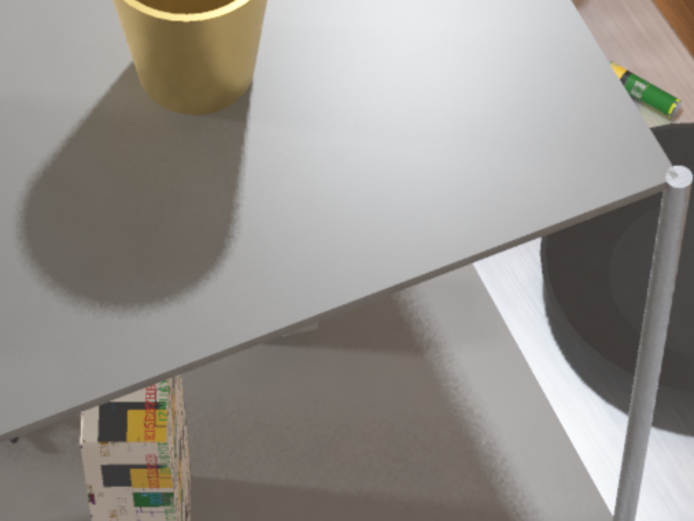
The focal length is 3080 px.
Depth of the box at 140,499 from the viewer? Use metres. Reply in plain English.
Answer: Close to 1.332 metres.
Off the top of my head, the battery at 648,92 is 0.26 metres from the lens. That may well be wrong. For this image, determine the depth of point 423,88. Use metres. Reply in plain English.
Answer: 1.24 metres, roughly.
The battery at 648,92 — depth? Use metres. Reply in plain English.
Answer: Maybe 1.607 metres.
